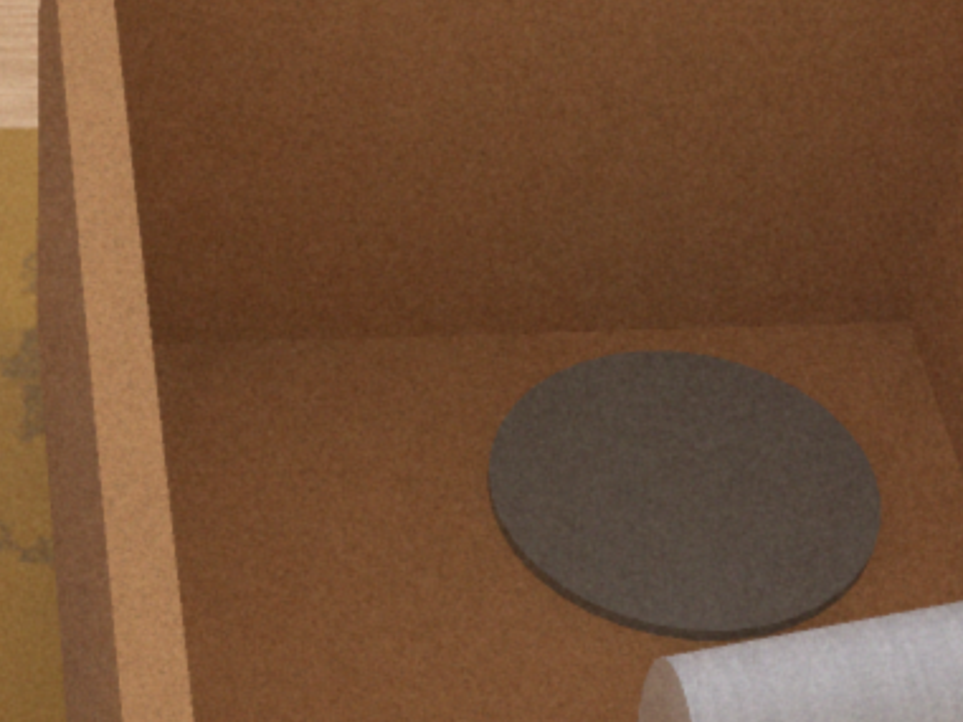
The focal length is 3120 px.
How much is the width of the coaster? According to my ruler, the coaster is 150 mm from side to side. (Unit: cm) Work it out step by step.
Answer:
Real size ≈ 15.0 cm (your figure)
There's nothing to calculate: the width is 15.0 cm.
